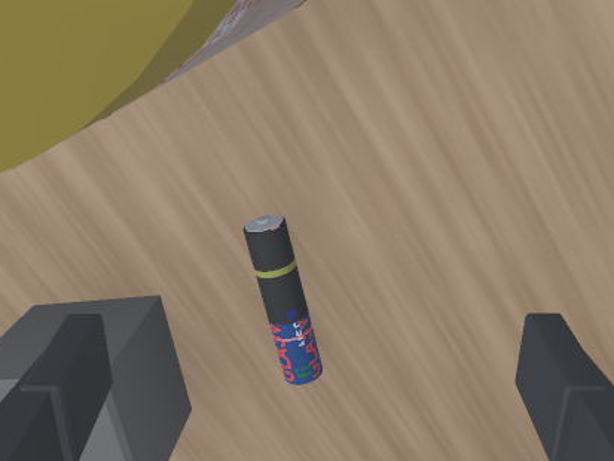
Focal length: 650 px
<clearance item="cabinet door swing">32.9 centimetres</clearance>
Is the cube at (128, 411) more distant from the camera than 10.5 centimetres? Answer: yes
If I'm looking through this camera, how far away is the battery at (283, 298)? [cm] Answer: I'd say 15.9 centimetres.
